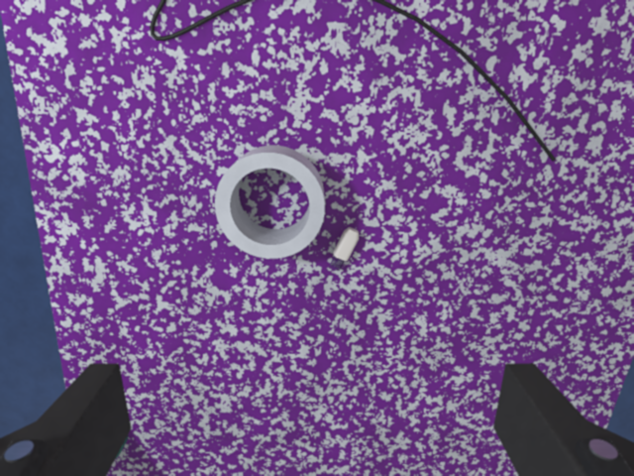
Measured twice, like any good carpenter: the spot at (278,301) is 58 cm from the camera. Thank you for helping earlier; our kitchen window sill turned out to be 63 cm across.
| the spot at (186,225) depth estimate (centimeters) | 54 |
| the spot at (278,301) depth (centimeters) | 58 |
